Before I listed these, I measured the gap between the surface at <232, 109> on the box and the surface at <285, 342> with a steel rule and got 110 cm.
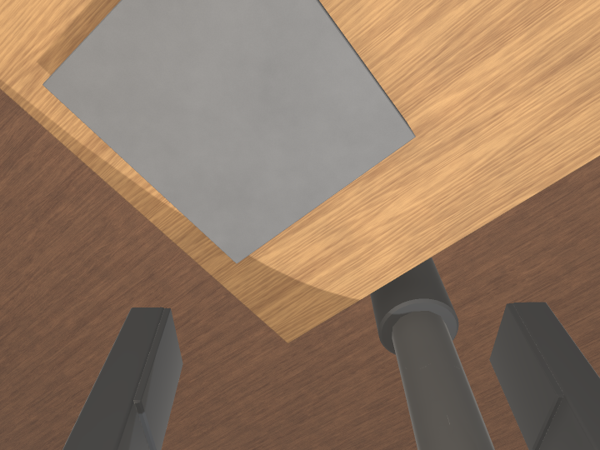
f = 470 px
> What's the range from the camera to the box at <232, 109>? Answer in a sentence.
Measured from the camera, the box at <232, 109> is 27.3 cm away.
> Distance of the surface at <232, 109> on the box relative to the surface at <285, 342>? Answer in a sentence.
Going straight from the surface at <232, 109> on the box to the surface at <285, 342> covers 110 cm.
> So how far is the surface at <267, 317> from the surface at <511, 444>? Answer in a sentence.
Taking depth into account, the surface at <267, 317> and the surface at <511, 444> are 149.2 cm apart.
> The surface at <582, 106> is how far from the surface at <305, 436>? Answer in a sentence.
The 3D distance between the surface at <305, 436> and the surface at <582, 106> comes to 143.3 cm.
